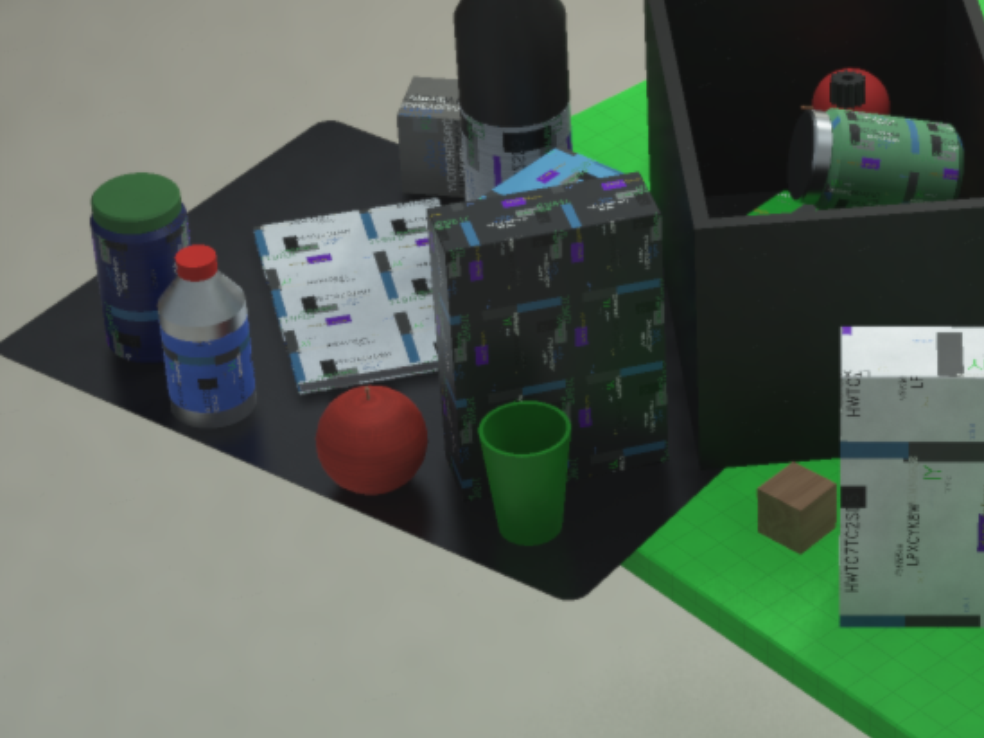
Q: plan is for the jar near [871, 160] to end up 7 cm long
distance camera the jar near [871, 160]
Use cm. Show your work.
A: Actual span ≈ 13.2 cm
Edge pixels: (789, 158), (963, 158)
Span in pixels = 963 − 789 = 174 px
Focal length ≈ 3410 px
Distance = focal length × actual span / span in pixels = 3410 × 13.2 / 174 = 258.7 cm
